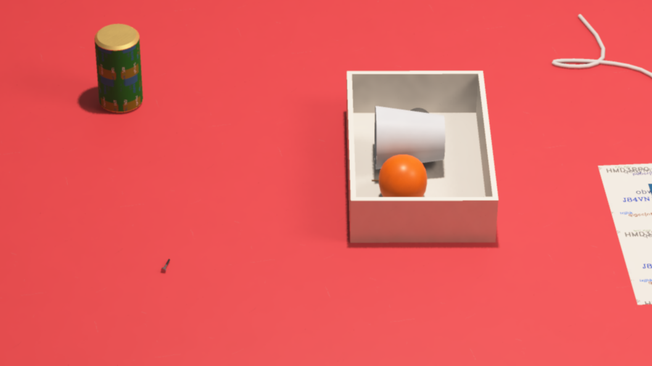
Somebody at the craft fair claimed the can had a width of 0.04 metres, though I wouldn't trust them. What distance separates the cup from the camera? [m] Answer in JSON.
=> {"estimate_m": 2.95}
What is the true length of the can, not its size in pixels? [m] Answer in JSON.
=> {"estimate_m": 0.13}
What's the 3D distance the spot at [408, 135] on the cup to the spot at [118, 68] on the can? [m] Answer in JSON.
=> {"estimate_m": 0.45}
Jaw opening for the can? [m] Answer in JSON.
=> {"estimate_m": 0.06}
